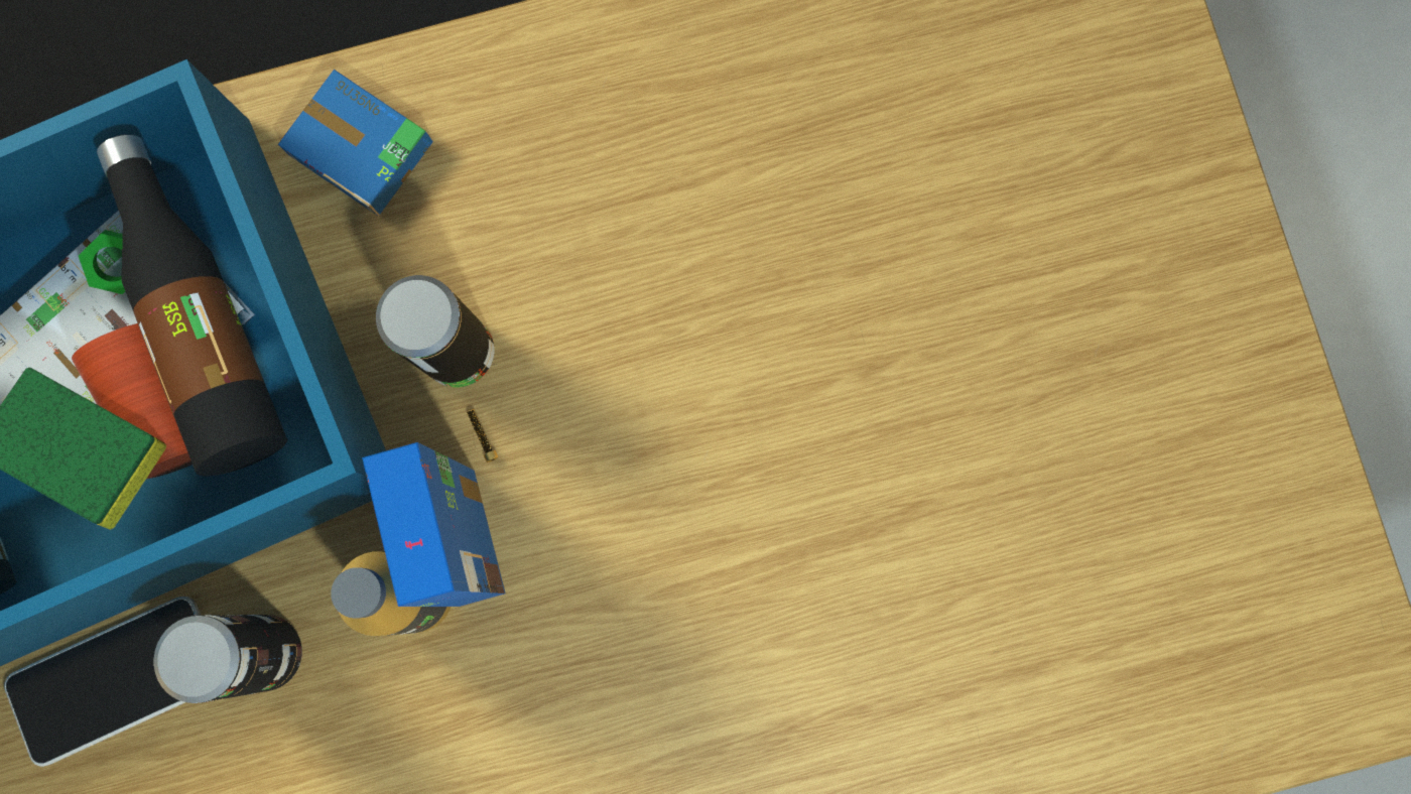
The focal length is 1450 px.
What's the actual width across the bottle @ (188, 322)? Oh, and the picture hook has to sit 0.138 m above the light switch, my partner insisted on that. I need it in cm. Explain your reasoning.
Depth ≈ 93.4 cm
Opposite edges: (136, 319), (224, 284)
Size in the image = √((224 − 136)² + (319 − 284)²) = 95 px
Actual size = depth × size in the image / focal length = 93.4 × 95 / 1450 = 6.1 cm
